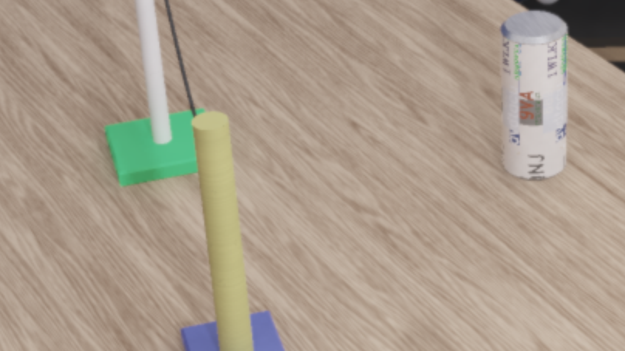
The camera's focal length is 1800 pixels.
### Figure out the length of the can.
0.14 m

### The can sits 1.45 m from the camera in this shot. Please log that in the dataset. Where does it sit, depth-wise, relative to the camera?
1.45 m

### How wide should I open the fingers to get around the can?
0.05 m

